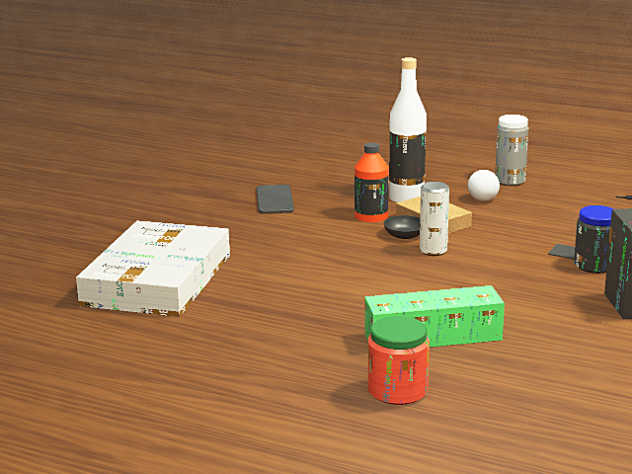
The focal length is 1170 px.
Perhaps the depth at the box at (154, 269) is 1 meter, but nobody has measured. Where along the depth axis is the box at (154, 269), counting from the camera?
I'd say 2.04 meters.
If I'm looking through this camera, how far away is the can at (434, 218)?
The can at (434, 218) sits about 2.18 meters away.
